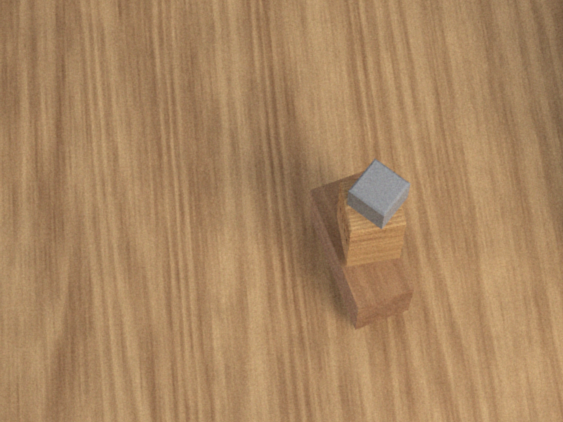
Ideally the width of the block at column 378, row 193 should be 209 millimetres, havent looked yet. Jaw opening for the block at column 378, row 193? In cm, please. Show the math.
Distance ≈ 73.0 cm
Edge pixels: (358, 178), (398, 208)
Apparent span = √((398 - 358)² + (208 - 178)²) = 50 px
Focal length ≈ 1170 px
Actual span = distance × apparent span / focal length = 73.0 × 50 / 1170 = 3.1 cm
